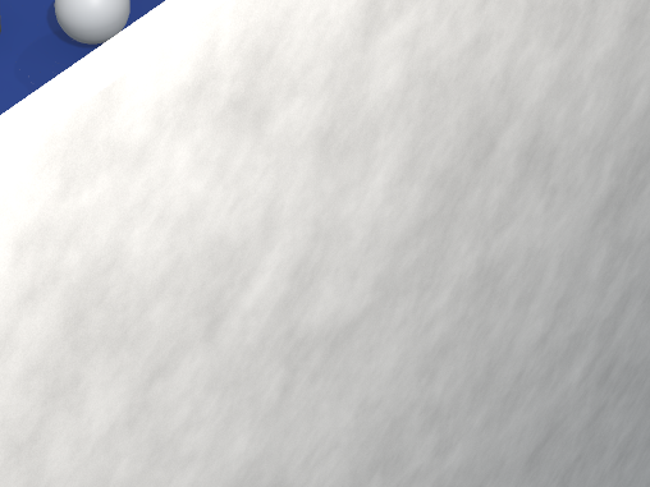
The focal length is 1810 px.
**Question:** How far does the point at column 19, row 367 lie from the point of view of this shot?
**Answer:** It's roughly 78.9 centimetres from the lens.

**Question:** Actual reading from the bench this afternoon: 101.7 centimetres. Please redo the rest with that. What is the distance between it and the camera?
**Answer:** That's 101.7 centimetres.

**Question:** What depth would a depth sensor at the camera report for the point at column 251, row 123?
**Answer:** The camera is 111.3 centimetres from the point at column 251, row 123.

